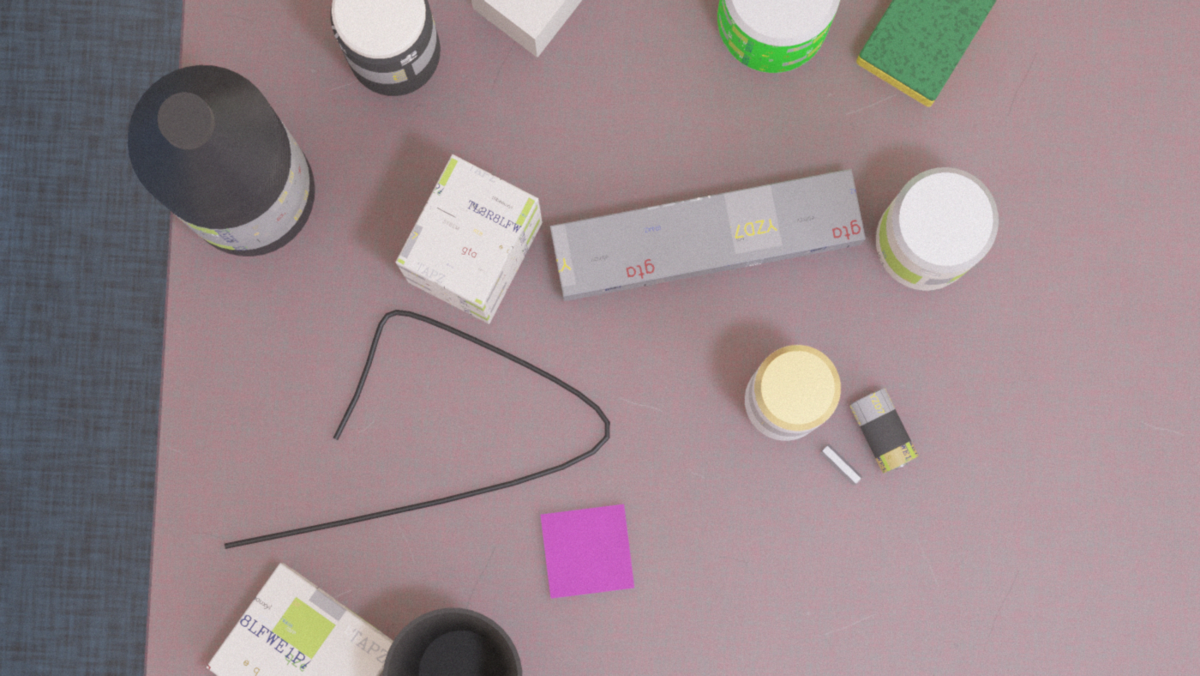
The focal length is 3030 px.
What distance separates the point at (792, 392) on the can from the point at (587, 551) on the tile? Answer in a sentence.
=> I'd say 20 centimeters.
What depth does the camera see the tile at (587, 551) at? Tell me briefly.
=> 198 centimeters or so.
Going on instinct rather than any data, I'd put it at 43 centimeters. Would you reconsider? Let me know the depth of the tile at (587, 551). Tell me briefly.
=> About 198 centimeters.
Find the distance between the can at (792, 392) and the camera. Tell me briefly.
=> Depth: 186 centimeters.
